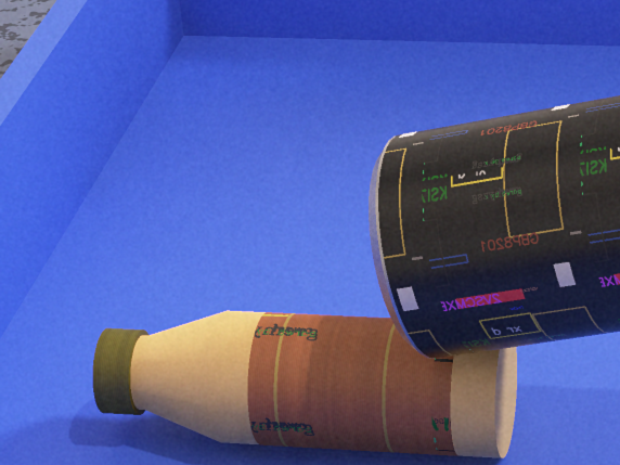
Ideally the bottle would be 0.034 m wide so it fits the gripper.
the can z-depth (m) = 0.79
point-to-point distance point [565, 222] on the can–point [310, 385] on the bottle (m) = 0.122
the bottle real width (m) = 0.045
